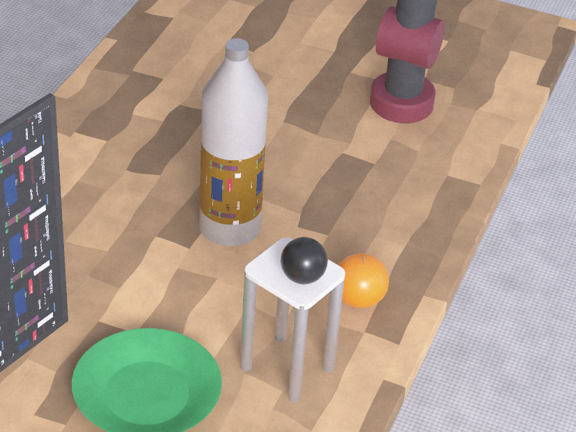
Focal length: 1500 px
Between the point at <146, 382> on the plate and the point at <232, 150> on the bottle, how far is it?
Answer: About 33 cm.
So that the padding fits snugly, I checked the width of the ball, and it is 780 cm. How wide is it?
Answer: About 6 cm, going by the photo. Is 780 cm a typo?
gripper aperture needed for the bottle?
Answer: About 9 cm.
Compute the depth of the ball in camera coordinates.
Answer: About 176 cm.
